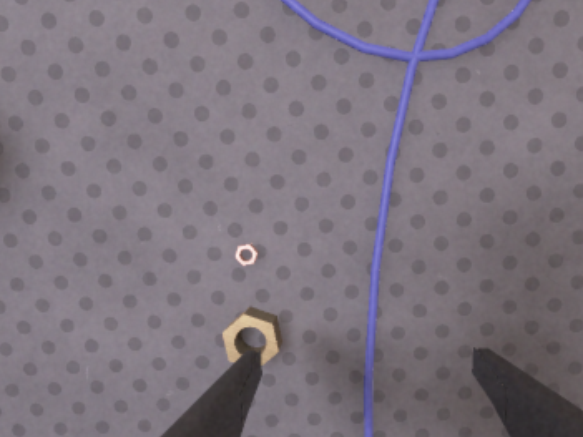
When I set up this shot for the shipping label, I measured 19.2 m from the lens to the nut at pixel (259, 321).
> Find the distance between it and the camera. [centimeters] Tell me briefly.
That 19.2 m doesn't fit this picture. I'd estimate 19.2 cm.
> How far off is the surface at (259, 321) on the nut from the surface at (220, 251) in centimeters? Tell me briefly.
Estimated: 4.2 cm.
